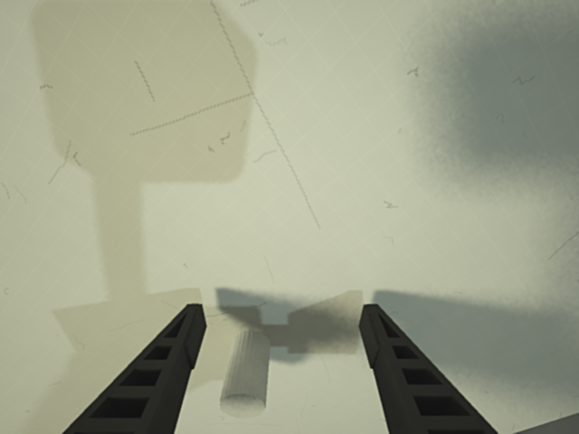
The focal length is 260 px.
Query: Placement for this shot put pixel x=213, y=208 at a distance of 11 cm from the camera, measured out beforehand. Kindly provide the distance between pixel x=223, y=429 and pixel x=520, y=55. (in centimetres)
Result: 27.3 cm
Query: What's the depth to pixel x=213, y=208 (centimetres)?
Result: 11 cm
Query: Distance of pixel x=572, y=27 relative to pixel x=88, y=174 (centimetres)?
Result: 17.1 cm
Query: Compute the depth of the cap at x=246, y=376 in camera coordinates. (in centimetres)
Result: 12.4 cm
